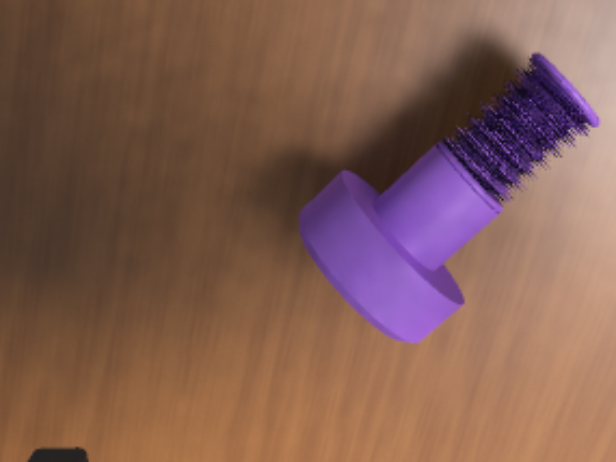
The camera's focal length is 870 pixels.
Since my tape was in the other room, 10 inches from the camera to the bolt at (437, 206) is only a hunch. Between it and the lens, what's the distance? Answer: ~6.8 inches
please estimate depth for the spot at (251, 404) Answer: ~8.6 inches
